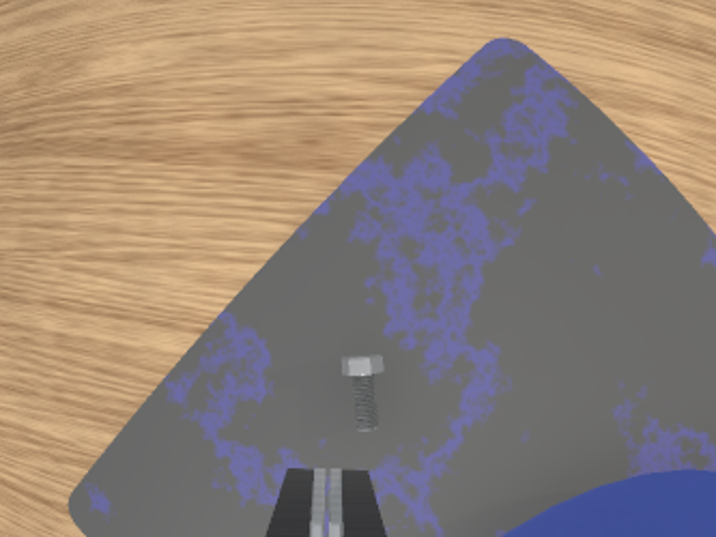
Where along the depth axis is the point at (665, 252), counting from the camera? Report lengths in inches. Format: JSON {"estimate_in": 8}
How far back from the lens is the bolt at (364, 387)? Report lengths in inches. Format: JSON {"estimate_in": 8}
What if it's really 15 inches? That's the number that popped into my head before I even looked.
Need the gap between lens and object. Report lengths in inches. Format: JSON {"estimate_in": 8}
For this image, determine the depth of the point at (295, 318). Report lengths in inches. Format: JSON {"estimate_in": 9}
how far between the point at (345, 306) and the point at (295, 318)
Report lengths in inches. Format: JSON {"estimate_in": 1}
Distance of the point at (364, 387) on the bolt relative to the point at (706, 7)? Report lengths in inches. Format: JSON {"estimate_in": 11}
